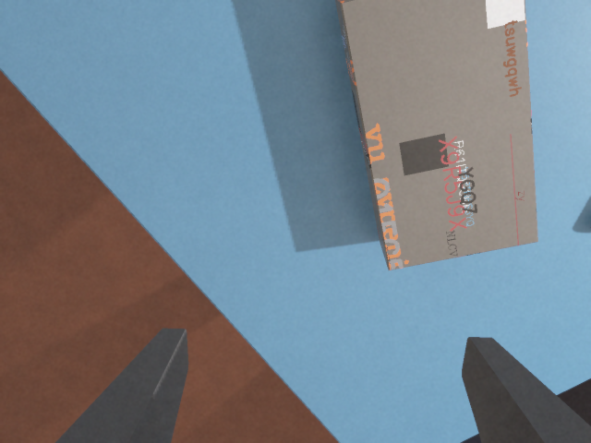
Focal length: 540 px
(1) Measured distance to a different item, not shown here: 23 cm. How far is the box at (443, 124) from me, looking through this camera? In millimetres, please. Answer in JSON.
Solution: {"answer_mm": 257}
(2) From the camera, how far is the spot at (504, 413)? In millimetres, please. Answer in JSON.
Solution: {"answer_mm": 135}
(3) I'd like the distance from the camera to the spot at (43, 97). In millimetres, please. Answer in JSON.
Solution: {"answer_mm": 291}
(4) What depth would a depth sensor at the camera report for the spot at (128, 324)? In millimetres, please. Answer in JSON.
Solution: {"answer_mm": 1345}
